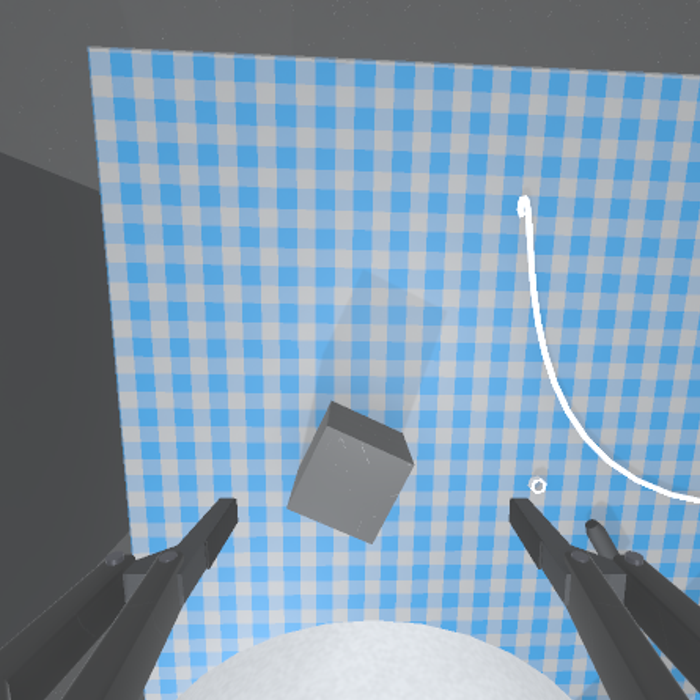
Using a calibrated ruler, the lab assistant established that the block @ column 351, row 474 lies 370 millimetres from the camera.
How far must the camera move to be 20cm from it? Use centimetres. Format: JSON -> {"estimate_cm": 17}
